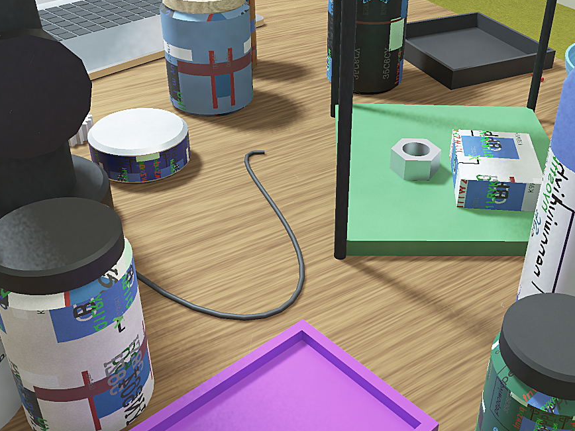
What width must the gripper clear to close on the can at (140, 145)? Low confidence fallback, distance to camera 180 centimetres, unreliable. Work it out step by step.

Depth ≈ 60.2 cm
Edges: (90, 151), (189, 140)
Span in pixels = √((189 − 90)² + (151 − 140)²) = 100 px
Focal length ≈ 690 px
Actual span = depth × span in pixels ÷ focal length = 60.2 × 100 ÷ 690 = 8.7 cm
